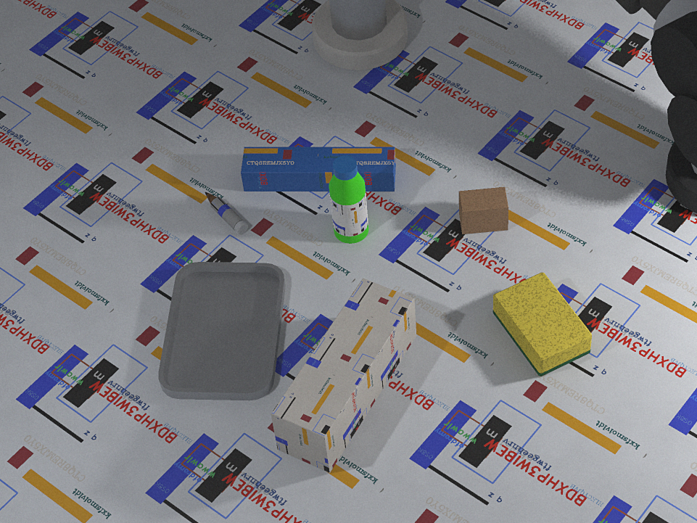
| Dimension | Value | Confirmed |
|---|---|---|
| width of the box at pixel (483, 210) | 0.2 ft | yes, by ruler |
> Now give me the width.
0.2 ft
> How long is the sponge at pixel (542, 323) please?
Roughly 0.4 ft
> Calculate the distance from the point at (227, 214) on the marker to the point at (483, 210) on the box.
Roughly 1.1 ft
